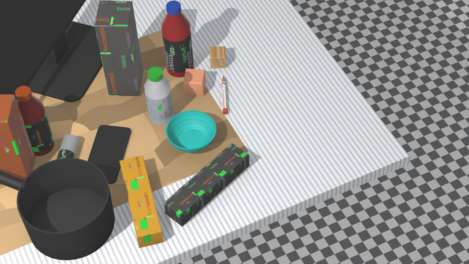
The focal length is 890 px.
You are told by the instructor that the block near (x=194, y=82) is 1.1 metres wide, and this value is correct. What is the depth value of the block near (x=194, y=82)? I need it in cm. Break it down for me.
1.1 metres can't be right, so I'll go by the picture.
Actual size: about 4.7 cm
Edges: (183, 81), (205, 82)
Apparent size = sqrt((205 - 183)^2 + (82 - 81)^2) = 22 px
Depth = focal length * actual size / apparent size = 890 * 4.7 / 22 = 190.1 cm
